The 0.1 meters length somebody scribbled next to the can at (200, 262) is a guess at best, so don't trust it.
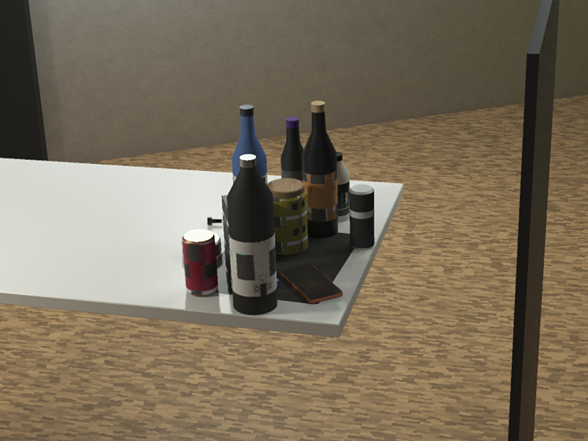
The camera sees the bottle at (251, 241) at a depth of 2.22 meters.
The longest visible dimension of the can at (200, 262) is 0.13 meters.
